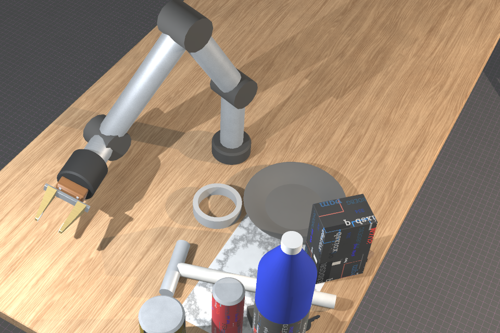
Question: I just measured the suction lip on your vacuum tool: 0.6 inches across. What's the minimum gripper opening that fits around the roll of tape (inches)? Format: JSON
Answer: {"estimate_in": 3.7}

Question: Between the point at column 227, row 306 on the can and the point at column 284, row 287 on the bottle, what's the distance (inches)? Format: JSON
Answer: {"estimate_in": 5.7}

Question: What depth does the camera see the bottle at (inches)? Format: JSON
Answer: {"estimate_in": 41}

